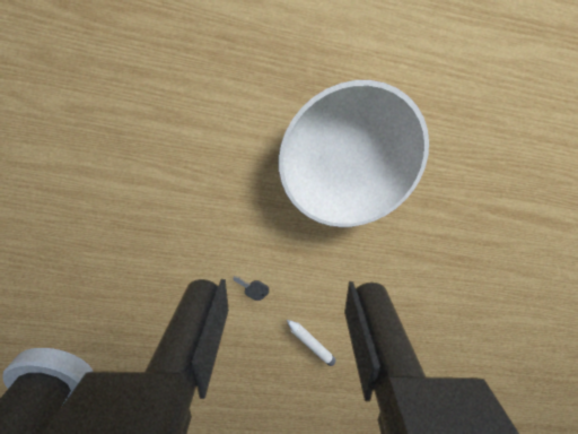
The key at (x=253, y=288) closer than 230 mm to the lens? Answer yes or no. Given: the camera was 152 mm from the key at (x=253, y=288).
yes
